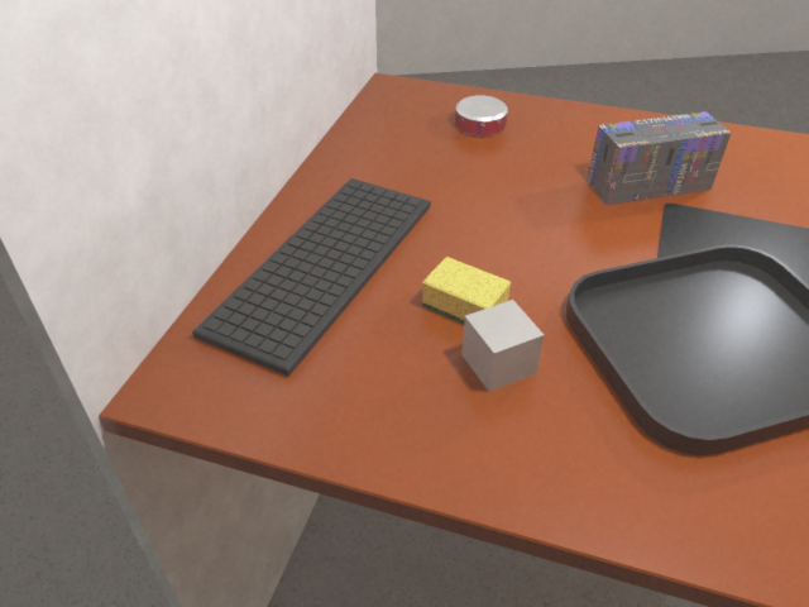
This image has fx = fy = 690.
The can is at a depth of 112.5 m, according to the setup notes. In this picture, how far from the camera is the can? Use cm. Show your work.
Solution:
112.5 m can't be right, so I'll go by the picture.
Actual size ≈ 8.1 cm
Edges: (455, 115), (506, 115)
Size in pixels = 506 - 455 = 51 px
Distance = focal length · actual size / size in pixels = 690 · 8.1 / 51 = 109.6 cm
